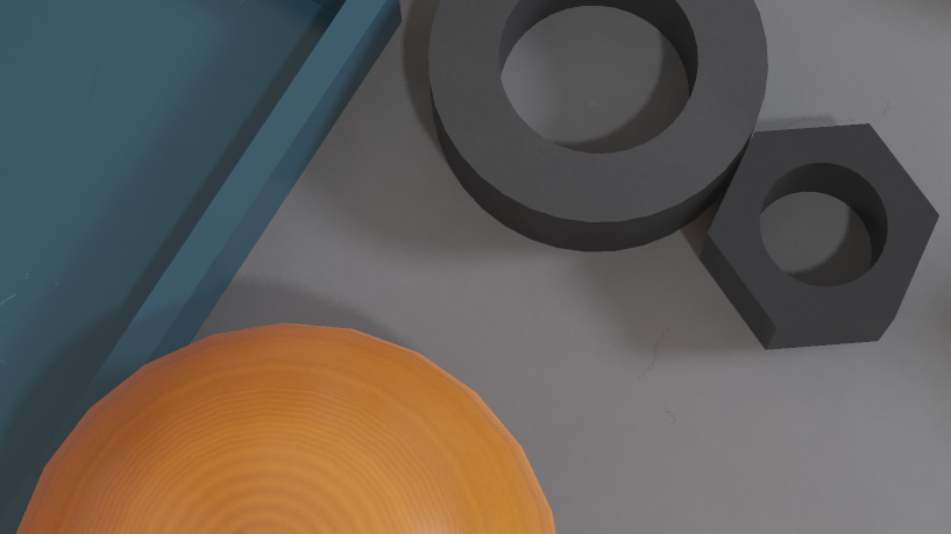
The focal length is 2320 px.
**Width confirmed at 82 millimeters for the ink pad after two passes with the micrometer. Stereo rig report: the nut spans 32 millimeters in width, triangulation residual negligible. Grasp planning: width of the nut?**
32 millimeters

